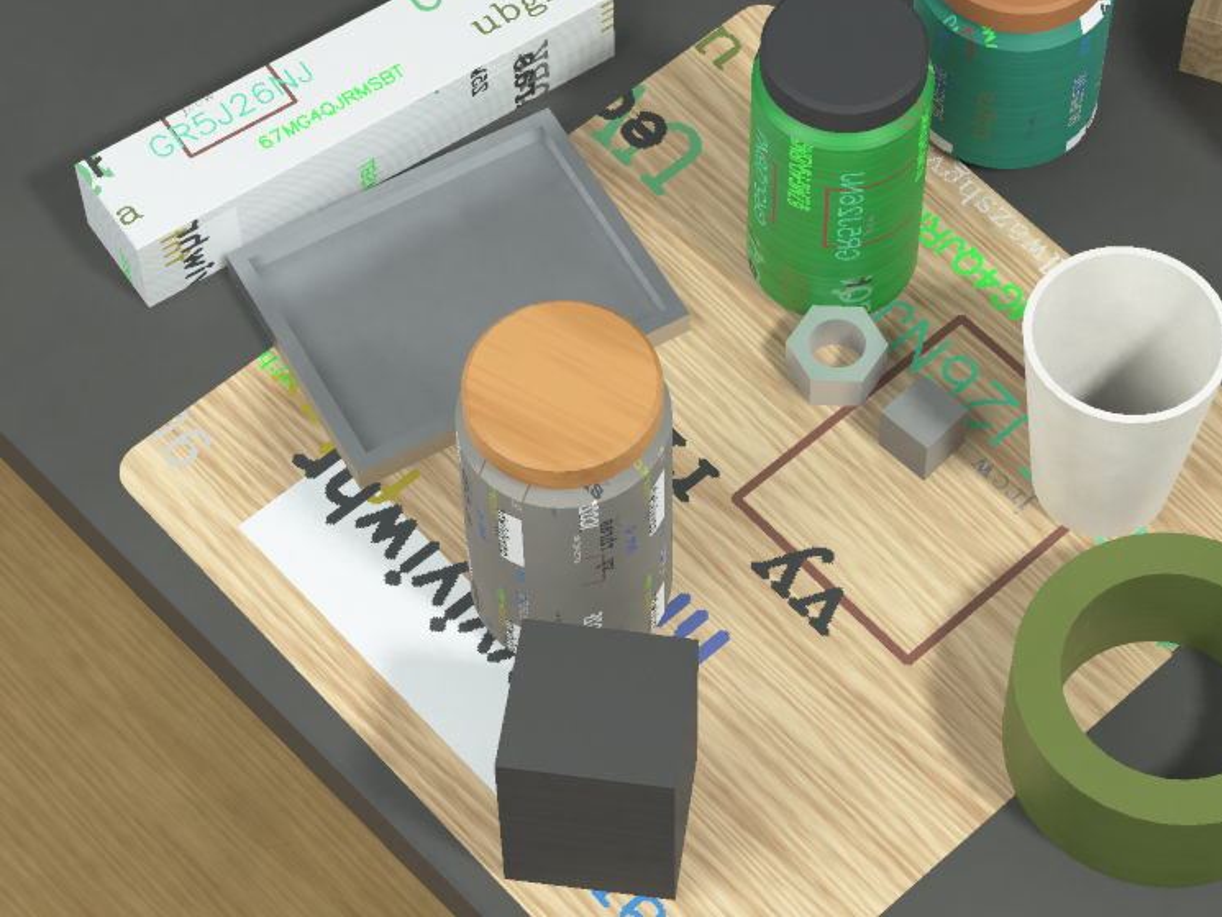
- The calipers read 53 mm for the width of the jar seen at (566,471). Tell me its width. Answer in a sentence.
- You said it's 53 mm.
